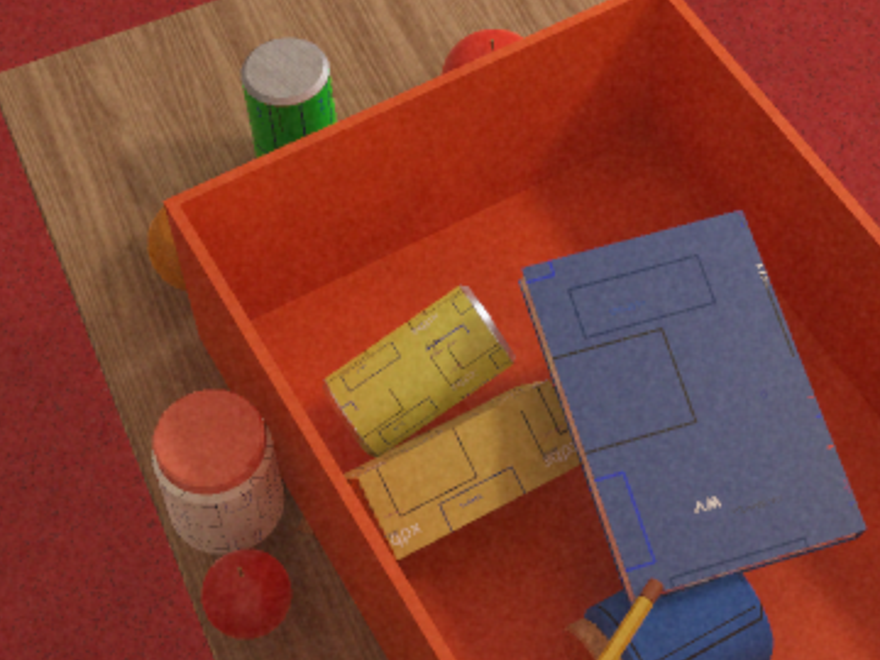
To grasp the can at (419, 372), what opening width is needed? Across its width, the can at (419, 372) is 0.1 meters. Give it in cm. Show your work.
True span ≈ 10.0 cm (your figure)
Answer: 10.0 cm
